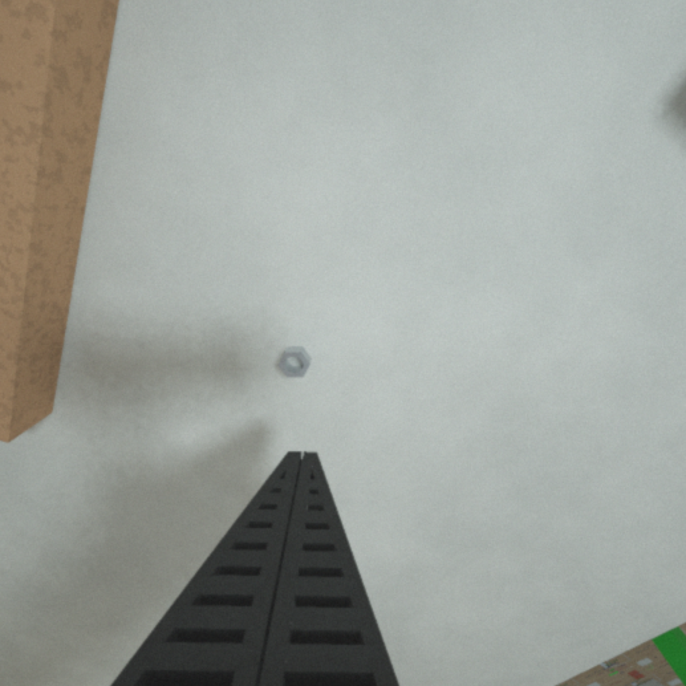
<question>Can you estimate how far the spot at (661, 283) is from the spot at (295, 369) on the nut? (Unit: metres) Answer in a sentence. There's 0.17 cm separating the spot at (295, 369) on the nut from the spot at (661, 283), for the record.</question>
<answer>0.17 cm can't be right. It looks like about 0.165 m.</answer>
